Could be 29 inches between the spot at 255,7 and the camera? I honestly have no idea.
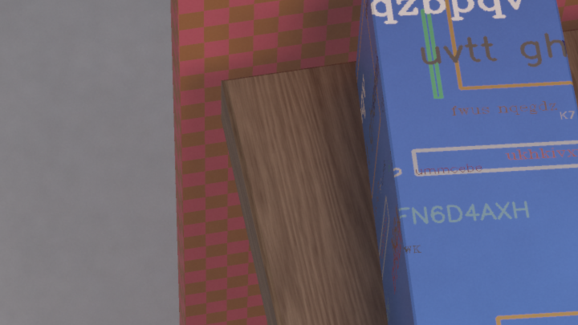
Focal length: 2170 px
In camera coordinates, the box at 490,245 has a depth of 29.1 inches.
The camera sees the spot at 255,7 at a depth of 35.6 inches.
